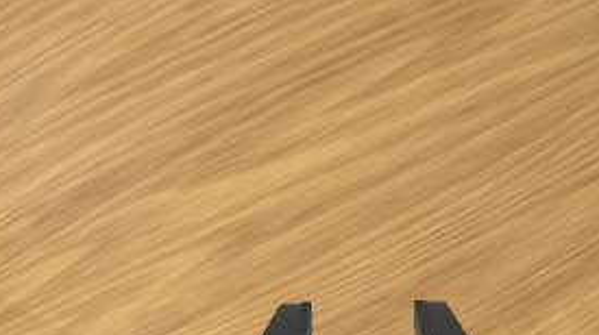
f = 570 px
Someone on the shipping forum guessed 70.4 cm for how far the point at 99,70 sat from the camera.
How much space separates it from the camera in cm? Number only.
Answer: 25.3
